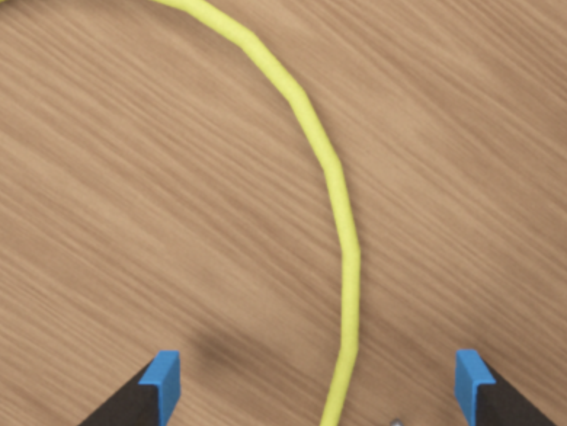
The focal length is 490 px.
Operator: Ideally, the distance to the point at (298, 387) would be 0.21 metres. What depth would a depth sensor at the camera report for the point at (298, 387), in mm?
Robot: Relative to the camera, the point at (298, 387) sits at a depth of 184 mm.
